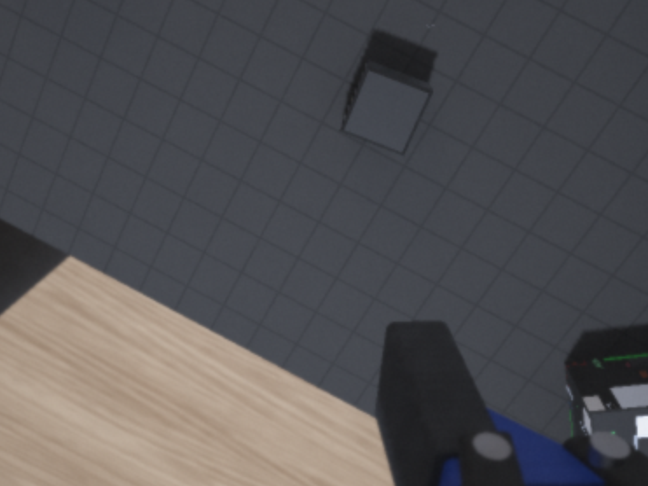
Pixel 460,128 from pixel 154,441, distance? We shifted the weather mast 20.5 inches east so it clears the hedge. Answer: 47.1 inches
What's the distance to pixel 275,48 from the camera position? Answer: 11.3 inches
